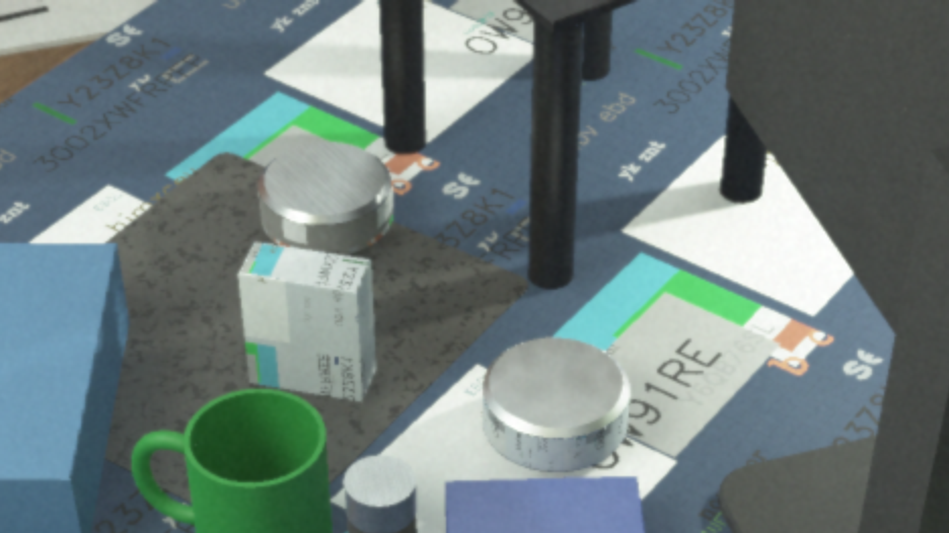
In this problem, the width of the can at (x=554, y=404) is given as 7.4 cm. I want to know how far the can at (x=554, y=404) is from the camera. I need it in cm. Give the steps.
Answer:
True size ≈ 7.4 cm, as given
Endpoints: (483, 405), (627, 405)
Size in pixels = 627 - 483 = 144 px
Focal length ≈ 2110 px
Depth = focal length × true size / size in pixels = 2110 × 7.4 / 144 = 108.4 cm
